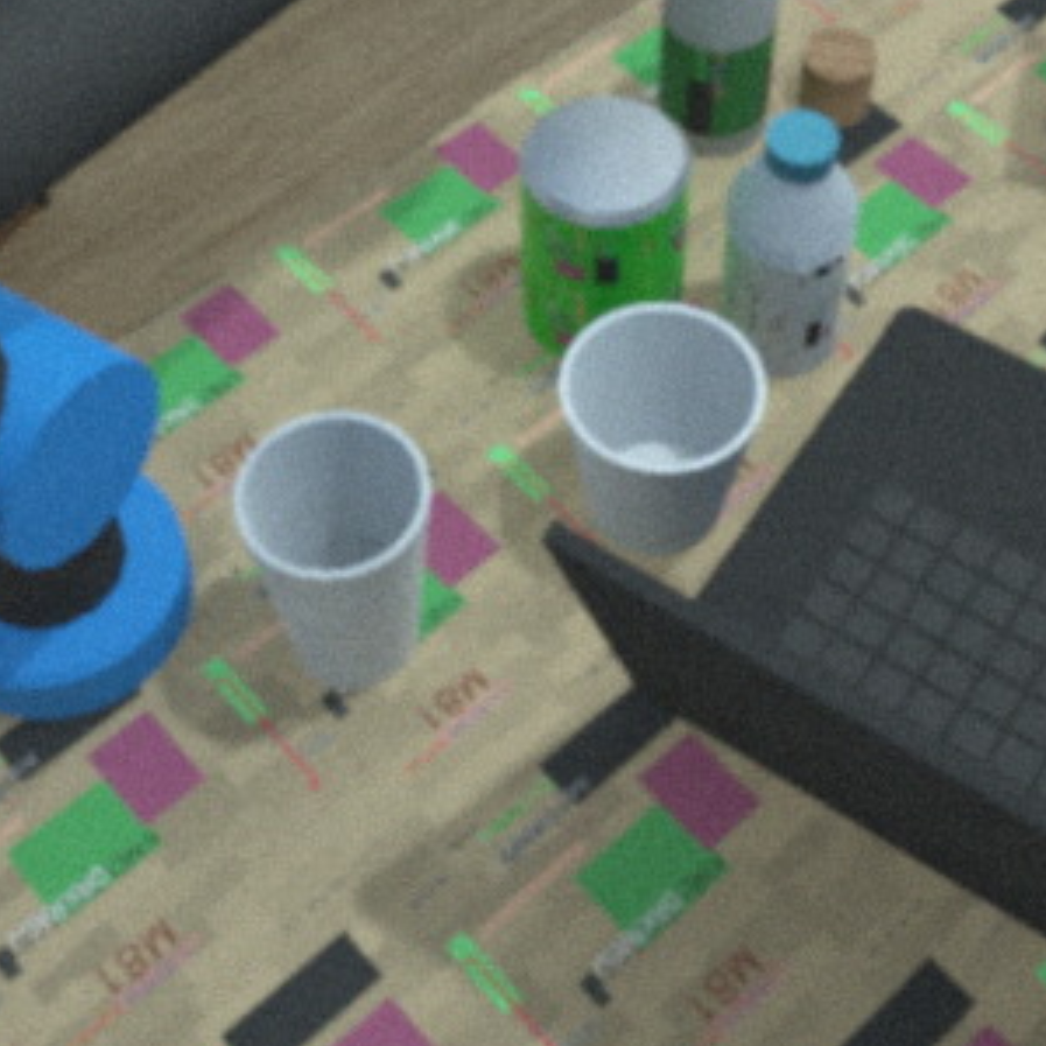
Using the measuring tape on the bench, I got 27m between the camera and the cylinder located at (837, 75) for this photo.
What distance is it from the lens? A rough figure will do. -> It looks closer to 0.99m, so I'd double-check that 27m.
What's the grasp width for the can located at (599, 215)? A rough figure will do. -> I'd estimate 0.07m.
